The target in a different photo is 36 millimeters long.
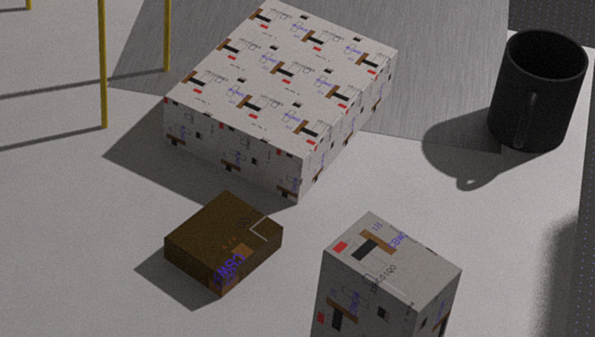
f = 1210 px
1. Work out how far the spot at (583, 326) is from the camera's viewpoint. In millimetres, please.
That's 2221 millimeters.
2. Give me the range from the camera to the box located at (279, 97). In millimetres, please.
The box located at (279, 97) sits about 1244 millimeters away.
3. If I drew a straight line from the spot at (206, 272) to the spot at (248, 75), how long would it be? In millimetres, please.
It comes to 244 millimeters.
